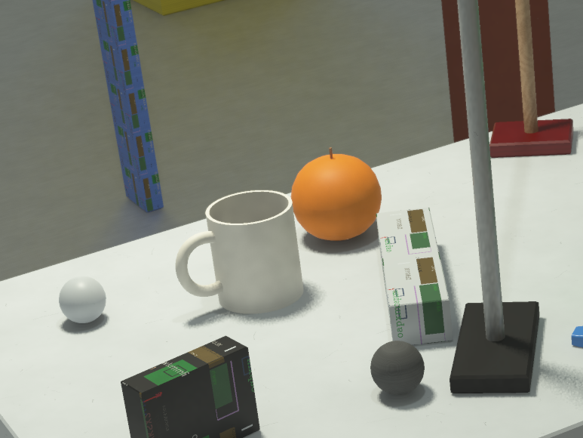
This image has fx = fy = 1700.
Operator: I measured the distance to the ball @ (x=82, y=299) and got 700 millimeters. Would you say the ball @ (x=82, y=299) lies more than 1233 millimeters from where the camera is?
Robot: No
